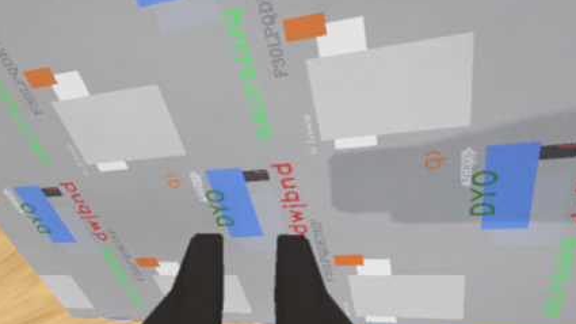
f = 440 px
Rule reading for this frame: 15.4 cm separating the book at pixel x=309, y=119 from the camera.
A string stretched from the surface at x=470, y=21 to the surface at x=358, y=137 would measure 4.8 cm.
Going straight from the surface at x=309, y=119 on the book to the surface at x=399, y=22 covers 4.2 cm.
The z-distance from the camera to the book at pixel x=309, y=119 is 15.4 cm.
